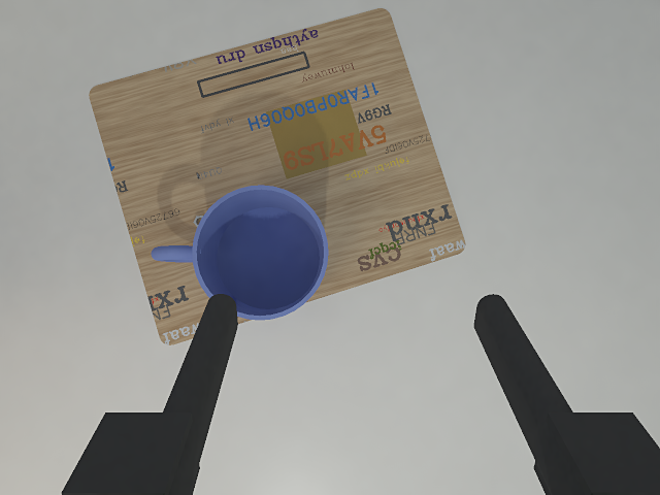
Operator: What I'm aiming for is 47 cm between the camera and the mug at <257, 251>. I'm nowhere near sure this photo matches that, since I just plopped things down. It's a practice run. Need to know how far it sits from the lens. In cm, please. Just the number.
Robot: 41.1
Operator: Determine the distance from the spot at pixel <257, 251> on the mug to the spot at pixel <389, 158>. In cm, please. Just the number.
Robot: 13.9
